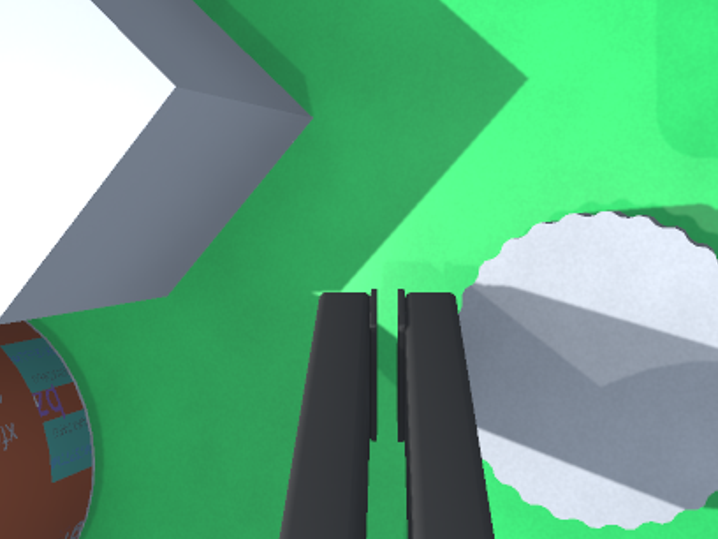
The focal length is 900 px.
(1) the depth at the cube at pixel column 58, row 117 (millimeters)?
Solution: ~151 mm.
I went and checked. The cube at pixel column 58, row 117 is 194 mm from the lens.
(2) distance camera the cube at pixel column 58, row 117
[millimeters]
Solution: 194 mm.
